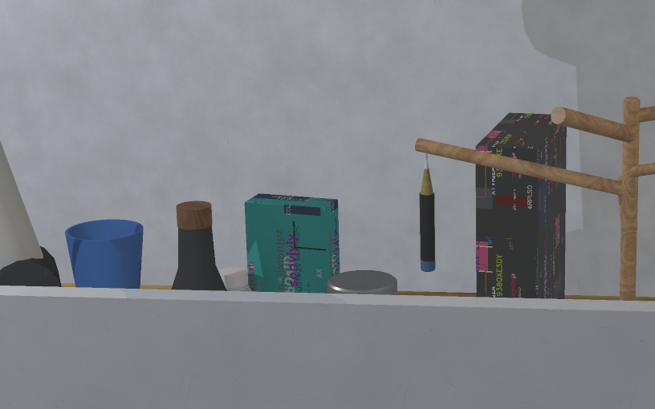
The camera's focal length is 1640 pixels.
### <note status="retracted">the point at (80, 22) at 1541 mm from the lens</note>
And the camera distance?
around 2096 mm

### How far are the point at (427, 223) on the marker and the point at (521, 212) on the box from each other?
around 231 mm

